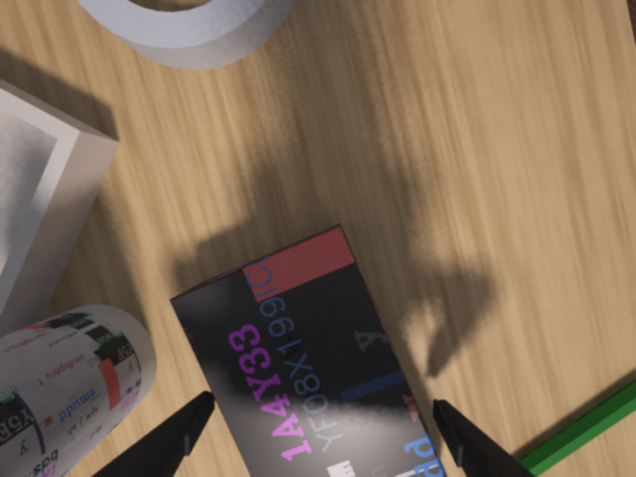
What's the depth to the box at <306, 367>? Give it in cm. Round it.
Somewhere near 14 cm.
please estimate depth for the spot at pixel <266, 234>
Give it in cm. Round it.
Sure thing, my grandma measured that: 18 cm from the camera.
The depth is 18 cm.
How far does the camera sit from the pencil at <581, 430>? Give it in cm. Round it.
17 cm.
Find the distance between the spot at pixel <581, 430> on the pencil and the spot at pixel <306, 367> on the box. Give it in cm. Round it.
Straight line: 14 cm.
